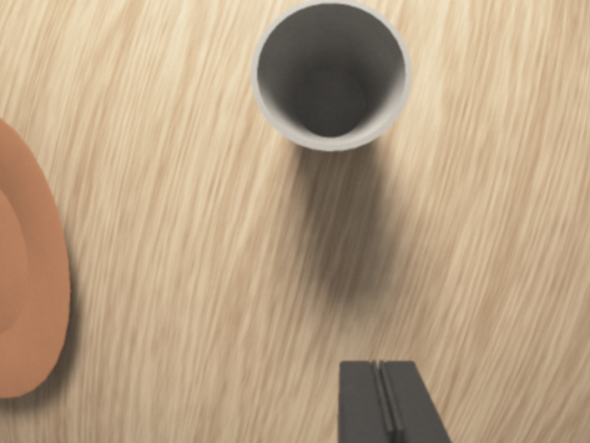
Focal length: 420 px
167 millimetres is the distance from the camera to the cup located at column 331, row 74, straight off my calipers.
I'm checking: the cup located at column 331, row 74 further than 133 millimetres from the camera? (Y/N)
Y
